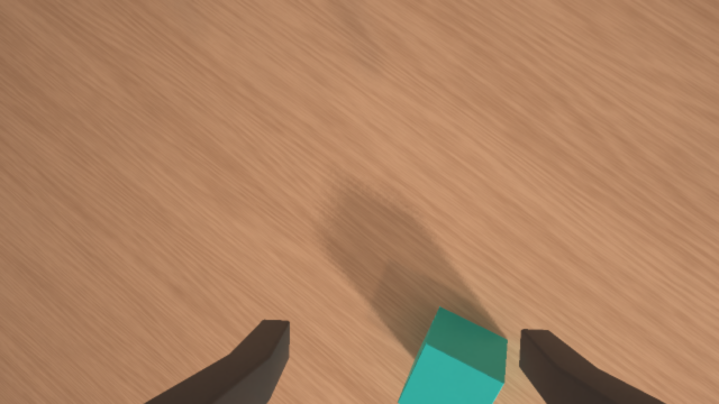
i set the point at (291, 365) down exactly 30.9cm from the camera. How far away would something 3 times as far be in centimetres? 92.7 cm
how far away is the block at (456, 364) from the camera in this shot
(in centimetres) 22.2 cm
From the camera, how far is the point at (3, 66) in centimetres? 33.2 cm
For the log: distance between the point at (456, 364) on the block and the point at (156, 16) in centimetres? 26.4 cm
